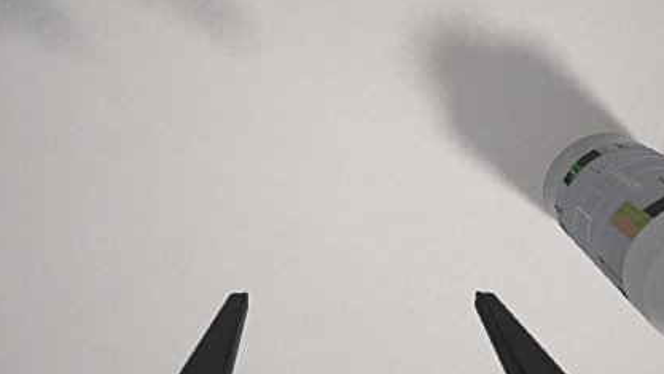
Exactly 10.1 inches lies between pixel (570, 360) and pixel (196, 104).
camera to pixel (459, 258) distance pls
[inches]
11.1 inches
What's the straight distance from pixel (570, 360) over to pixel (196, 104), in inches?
10.1 inches
